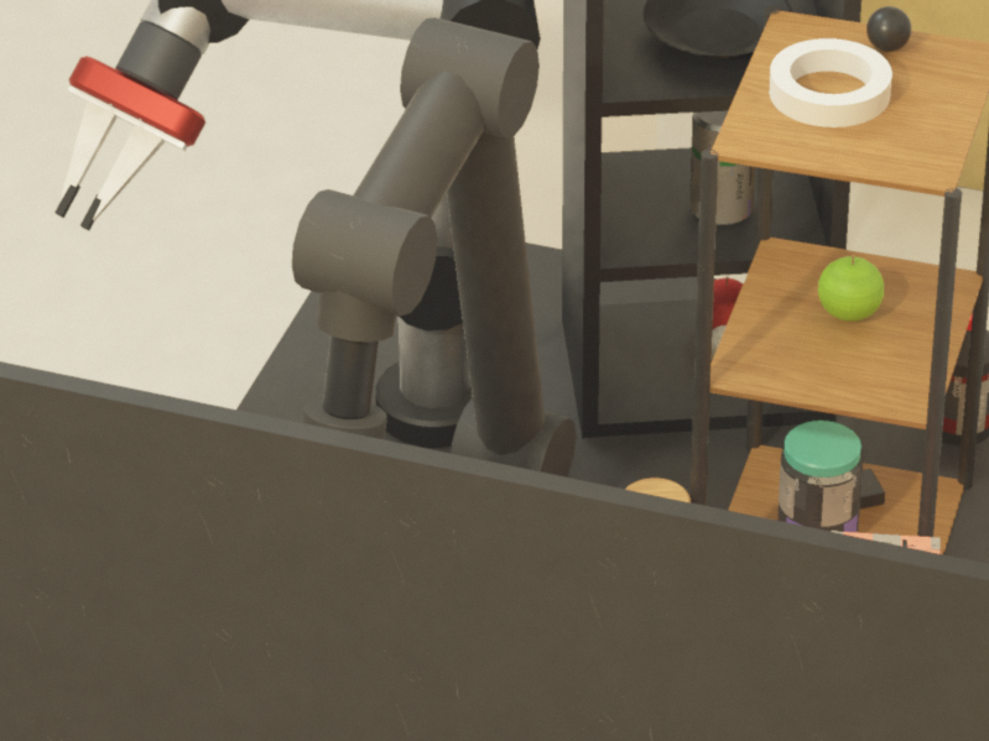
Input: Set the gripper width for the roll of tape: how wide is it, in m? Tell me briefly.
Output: The physical width of the roll of tape comes out to 0.11 m.
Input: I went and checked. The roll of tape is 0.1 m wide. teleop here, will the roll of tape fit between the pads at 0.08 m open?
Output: nope
